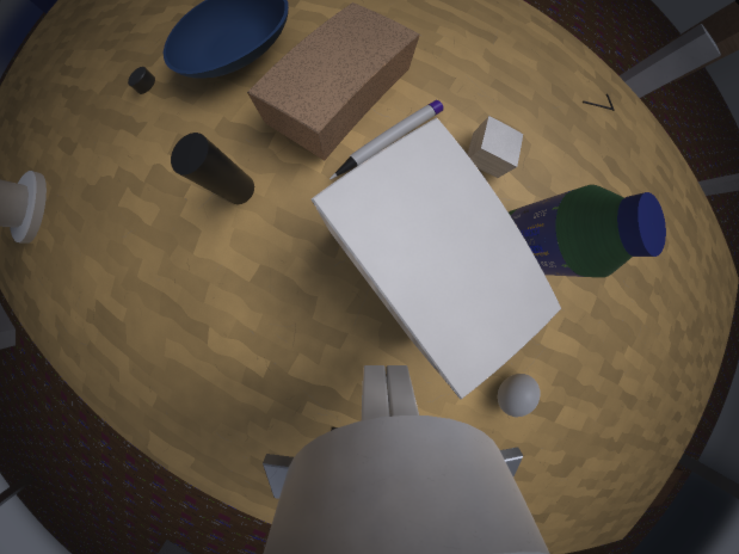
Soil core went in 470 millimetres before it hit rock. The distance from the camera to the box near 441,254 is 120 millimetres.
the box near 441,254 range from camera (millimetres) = 120
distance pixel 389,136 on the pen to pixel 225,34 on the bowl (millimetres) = 234
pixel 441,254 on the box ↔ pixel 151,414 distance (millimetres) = 328
